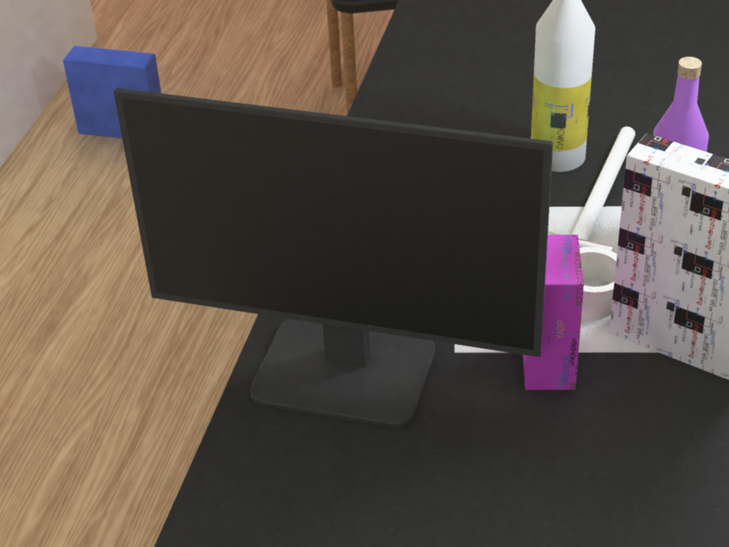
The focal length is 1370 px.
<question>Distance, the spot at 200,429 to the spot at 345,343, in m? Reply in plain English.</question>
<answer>The vector from the spot at 200,429 to the spot at 345,343 has a length of 0.99 m.</answer>
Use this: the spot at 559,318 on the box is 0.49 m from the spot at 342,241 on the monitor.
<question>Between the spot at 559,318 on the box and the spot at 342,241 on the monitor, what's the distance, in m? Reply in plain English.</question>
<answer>As the crow flies, the spot at 559,318 on the box to the spot at 342,241 on the monitor is 0.49 m.</answer>
